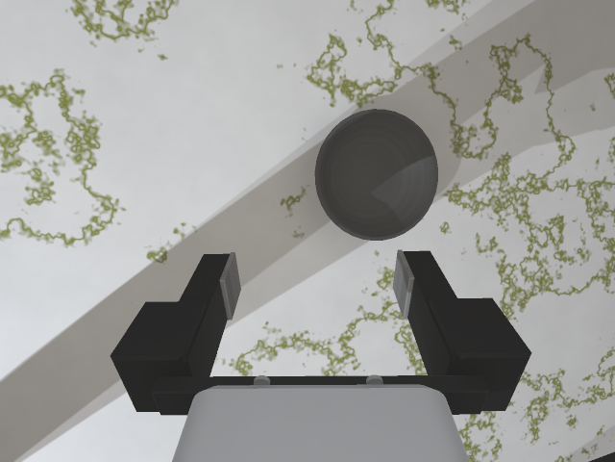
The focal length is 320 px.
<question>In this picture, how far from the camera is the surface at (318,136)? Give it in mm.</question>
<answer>That's 282 mm.</answer>
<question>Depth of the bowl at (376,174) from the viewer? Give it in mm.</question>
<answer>It's roughly 290 mm from the lens.</answer>
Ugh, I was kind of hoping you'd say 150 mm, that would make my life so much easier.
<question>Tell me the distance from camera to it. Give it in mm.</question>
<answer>Close to 290 mm.</answer>
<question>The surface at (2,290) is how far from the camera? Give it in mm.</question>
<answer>About 253 mm.</answer>
